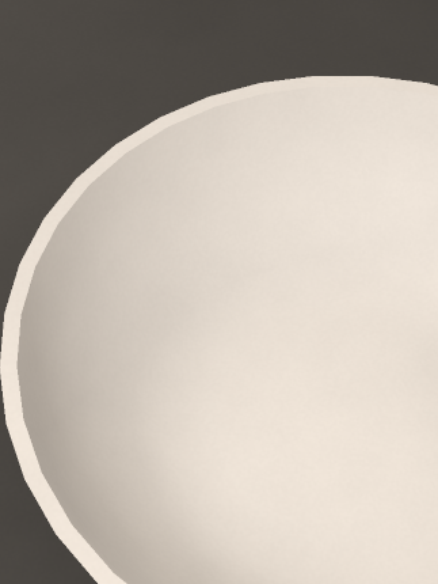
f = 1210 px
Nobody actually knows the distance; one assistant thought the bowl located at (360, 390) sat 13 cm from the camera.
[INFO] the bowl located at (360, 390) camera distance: 24 cm
